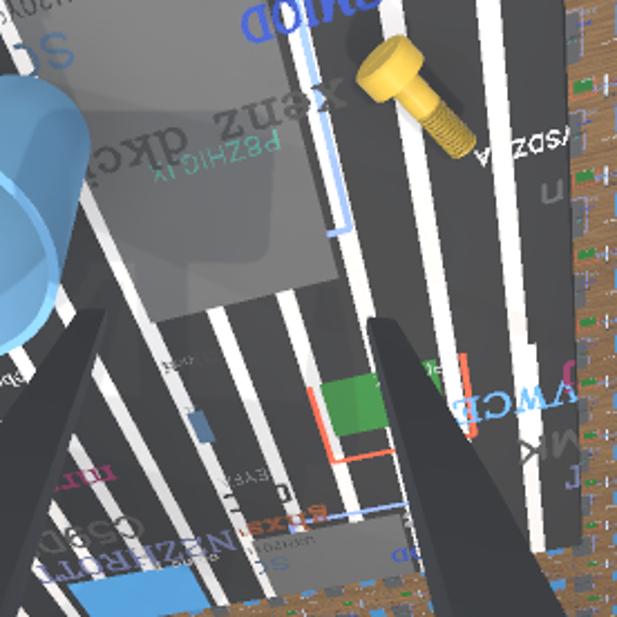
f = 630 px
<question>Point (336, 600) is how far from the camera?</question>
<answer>1882 mm</answer>
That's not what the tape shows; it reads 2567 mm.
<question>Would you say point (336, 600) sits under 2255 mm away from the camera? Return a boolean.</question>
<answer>false</answer>
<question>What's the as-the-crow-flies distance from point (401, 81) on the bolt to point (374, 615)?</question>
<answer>2690 mm</answer>
